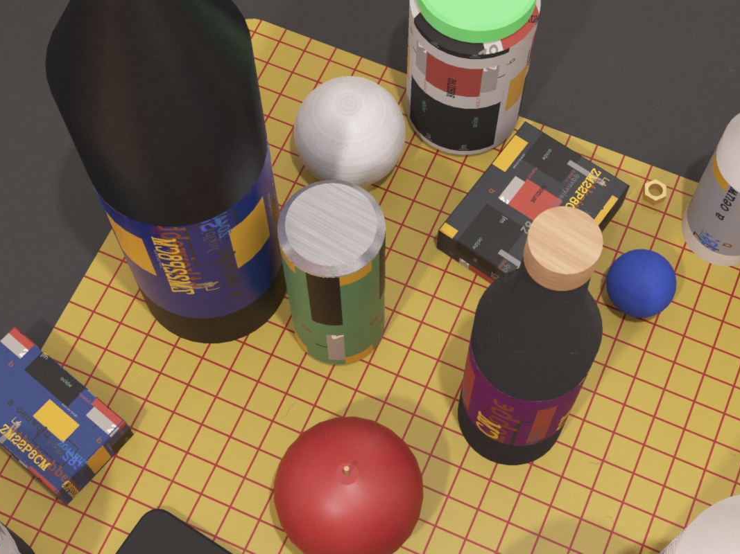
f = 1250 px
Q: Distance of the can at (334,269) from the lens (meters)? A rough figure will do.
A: around 0.6 m
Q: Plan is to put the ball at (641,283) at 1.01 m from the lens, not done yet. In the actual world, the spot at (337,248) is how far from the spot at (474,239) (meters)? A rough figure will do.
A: around 0.14 m
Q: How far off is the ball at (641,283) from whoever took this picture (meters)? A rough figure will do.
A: around 0.7 m
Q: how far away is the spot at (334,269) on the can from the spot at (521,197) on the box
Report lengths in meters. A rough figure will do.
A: around 0.18 m
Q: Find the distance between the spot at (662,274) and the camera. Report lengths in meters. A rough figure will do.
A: around 0.7 m
